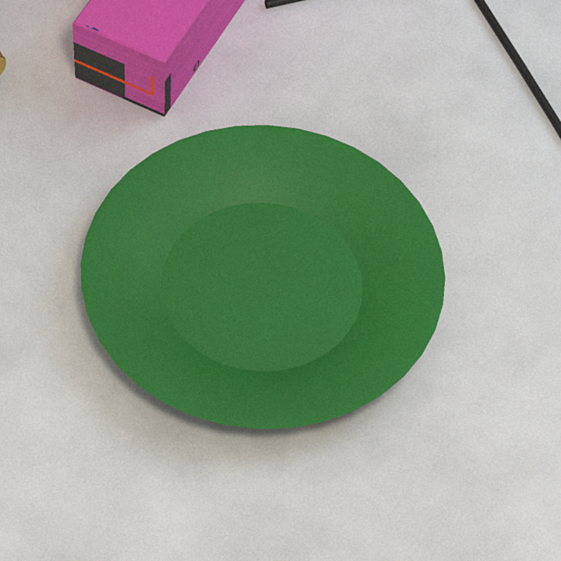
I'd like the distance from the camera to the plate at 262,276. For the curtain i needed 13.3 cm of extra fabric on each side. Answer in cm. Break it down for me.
Physical size ≈ 14.3 cm
Endpoints: (82, 256), (443, 297)
Size in the image = √((443 - 82)² + (297 - 256)²) = 363 px
Focal length ≈ 2270 px
Depth = focal length × physical size / size in the image = 2270 × 14.3 / 363 = 89.4 cm
